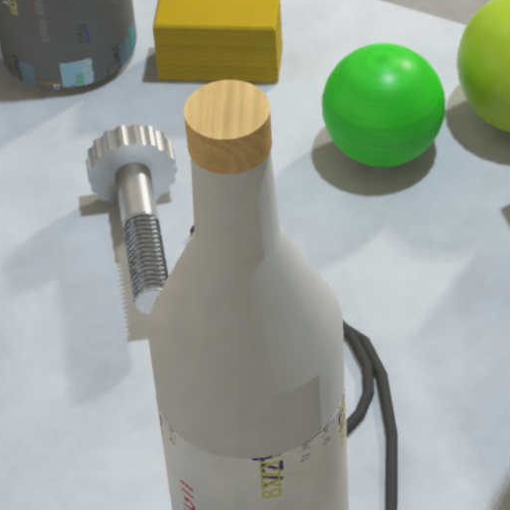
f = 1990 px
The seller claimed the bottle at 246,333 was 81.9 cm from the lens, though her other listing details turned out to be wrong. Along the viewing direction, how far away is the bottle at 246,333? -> Close to 73.5 cm.
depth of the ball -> 104 cm or so.
